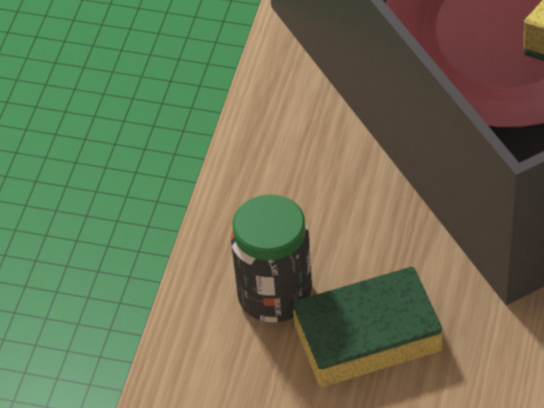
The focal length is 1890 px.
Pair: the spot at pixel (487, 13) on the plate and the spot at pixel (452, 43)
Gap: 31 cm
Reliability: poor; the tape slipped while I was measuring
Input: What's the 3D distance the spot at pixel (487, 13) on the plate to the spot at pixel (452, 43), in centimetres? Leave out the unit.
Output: 4
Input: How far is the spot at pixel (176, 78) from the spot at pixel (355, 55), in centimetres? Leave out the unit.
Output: 128
